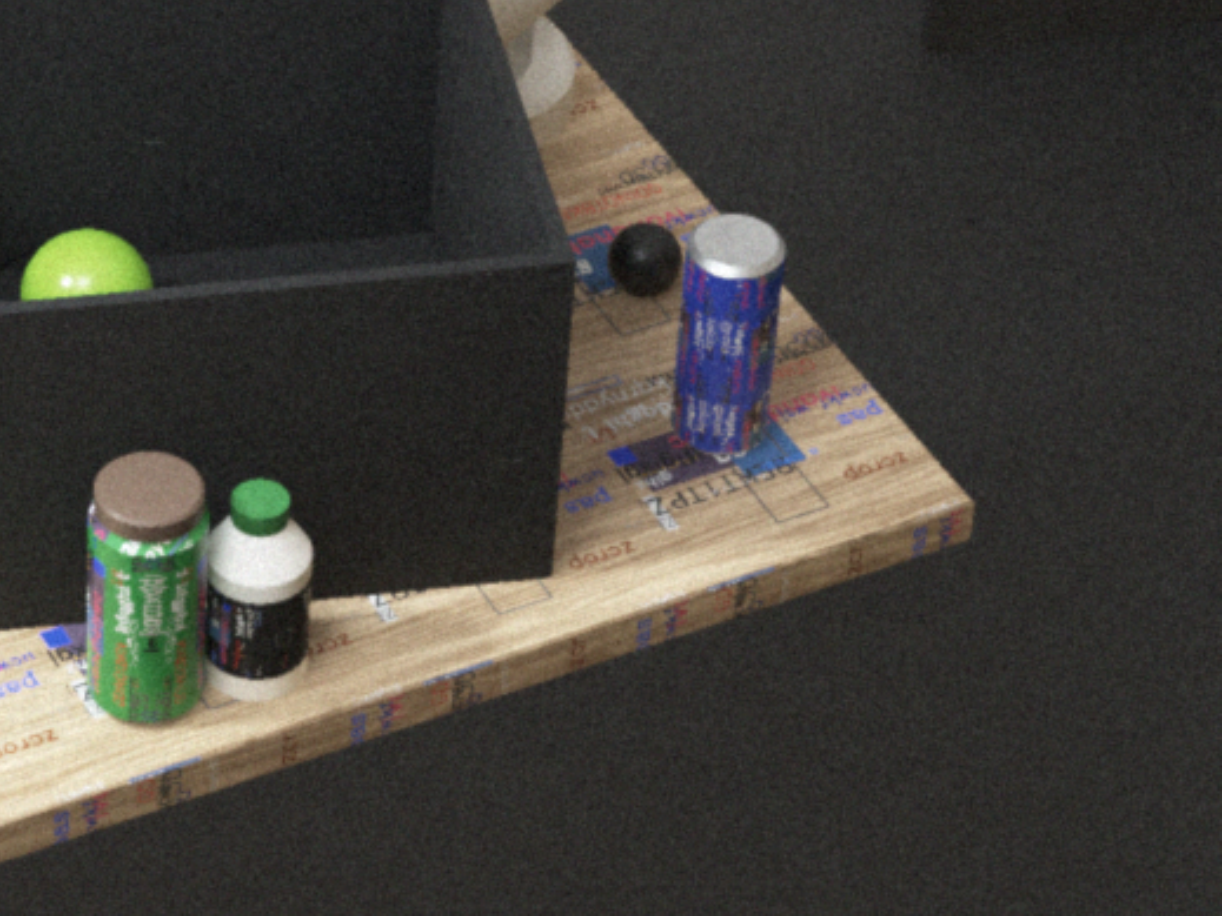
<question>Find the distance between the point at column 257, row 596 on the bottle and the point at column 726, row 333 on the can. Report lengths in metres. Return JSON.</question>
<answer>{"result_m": 0.32}</answer>
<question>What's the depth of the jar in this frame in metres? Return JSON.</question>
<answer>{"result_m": 3.03}</answer>
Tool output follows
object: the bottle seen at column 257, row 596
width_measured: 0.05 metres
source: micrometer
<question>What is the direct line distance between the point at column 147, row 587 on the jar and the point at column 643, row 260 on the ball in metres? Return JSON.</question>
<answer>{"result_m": 0.43}</answer>
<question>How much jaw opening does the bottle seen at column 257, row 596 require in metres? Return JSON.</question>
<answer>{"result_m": 0.05}</answer>
